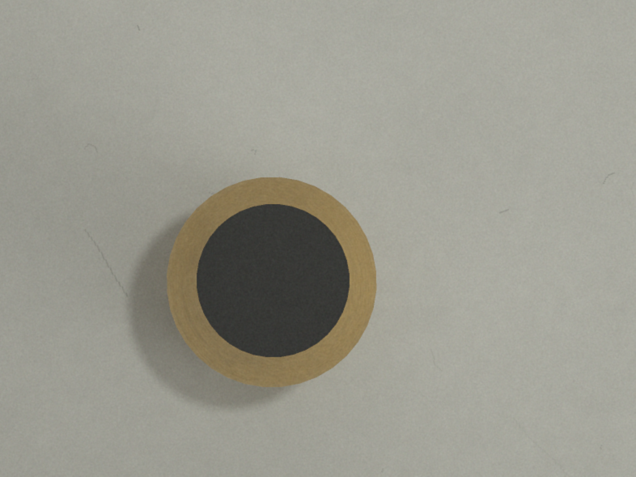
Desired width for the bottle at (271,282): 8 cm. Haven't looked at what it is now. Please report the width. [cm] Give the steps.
Depth: about 49.1 cm
Opposite edges: (167, 282), (375, 282)
Apparent span = 375 - 167 = 208 px
Focal length: about 2350 px
Actual span = depth * apparent span / focal length = 49.1 * 208 / 2350 = 4.3 cm
